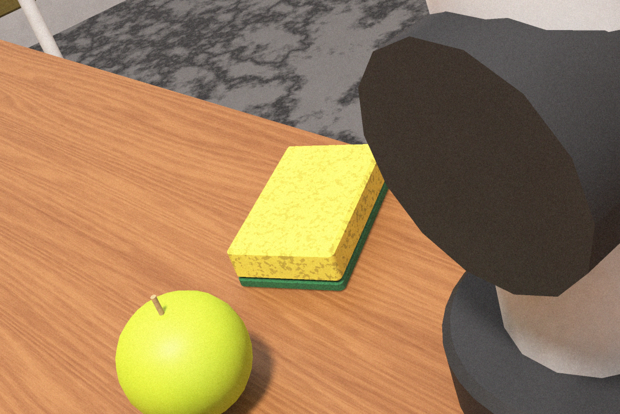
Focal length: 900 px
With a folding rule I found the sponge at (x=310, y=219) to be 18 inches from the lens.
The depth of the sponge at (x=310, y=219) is 18 inches.
